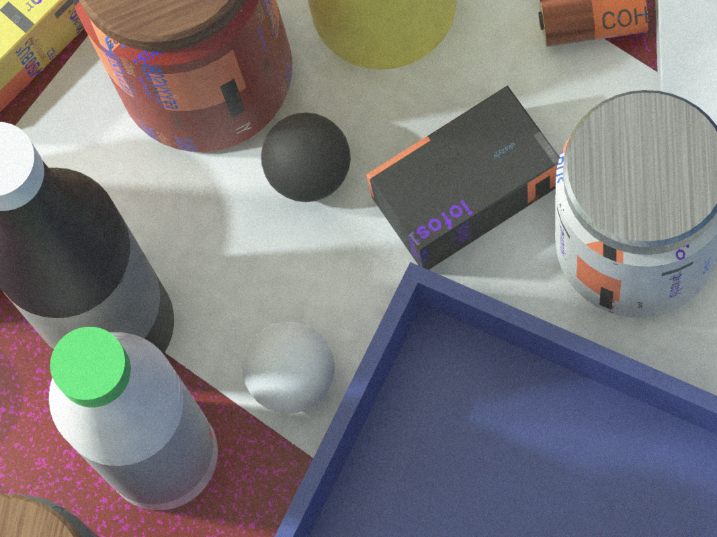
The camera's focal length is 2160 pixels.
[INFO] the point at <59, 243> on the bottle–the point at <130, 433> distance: 0.08 meters
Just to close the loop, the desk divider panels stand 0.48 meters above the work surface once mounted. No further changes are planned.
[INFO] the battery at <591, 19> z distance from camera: 1.04 meters
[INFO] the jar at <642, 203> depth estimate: 0.92 meters
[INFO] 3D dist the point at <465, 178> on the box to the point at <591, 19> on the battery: 0.1 meters
